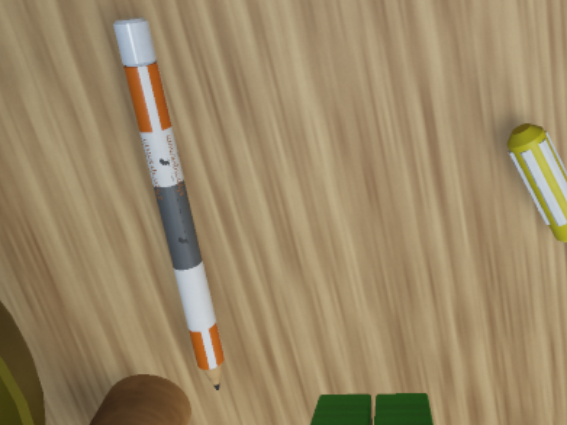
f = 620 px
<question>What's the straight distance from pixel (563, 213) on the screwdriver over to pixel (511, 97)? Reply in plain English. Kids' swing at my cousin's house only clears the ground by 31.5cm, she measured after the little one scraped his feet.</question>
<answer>approx 4.1cm</answer>
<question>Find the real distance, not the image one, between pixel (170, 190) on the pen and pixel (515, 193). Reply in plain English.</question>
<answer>It comes to 11.3cm.</answer>
